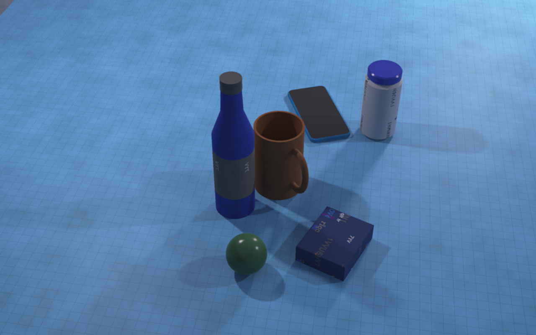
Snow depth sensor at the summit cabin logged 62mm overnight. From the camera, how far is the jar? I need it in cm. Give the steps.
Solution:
Real size ≈ 13.3 cm
Edges: (375, 139), (386, 60)
Apparent size = √((386 - 375)² + (139 - 60)²) = 80 px
Focal length ≈ 710 px
Depth = focal length × real size / apparent size = 710 × 13.3 / 80 = 118.0 cm
